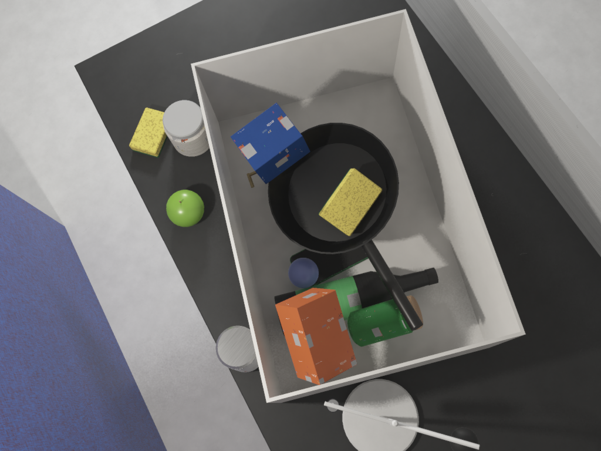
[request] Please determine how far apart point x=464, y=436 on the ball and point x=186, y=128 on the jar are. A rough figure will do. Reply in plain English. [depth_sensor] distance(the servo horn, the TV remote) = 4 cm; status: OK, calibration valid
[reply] Close to 74 cm.
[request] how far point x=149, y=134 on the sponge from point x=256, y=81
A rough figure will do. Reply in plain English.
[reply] The distance is about 26 cm.
